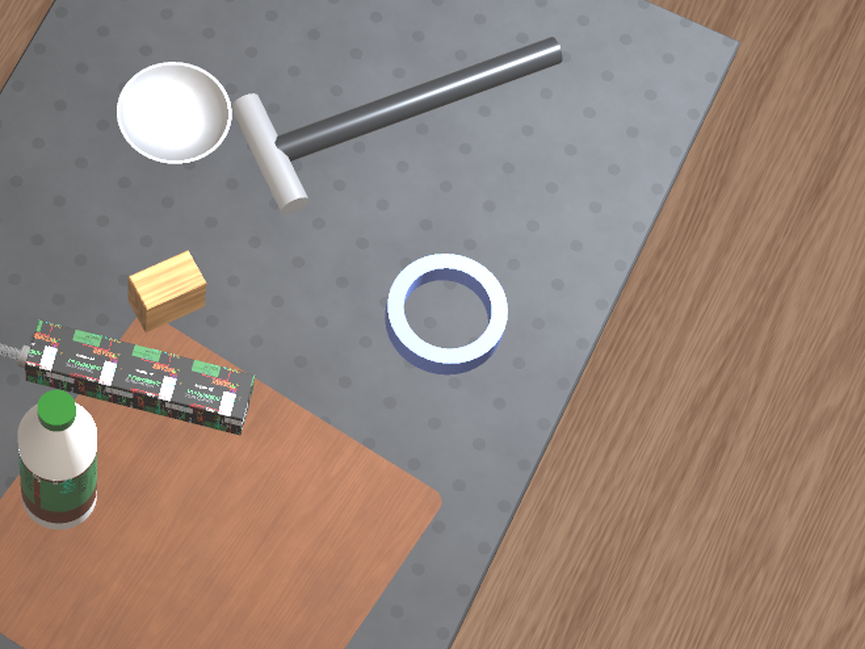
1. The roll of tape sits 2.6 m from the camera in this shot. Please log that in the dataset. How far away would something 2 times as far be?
5.2 m
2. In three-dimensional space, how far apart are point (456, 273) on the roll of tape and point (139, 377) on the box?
0.31 m
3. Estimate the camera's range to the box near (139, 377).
2.52 m
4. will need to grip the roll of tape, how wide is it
0.11 m
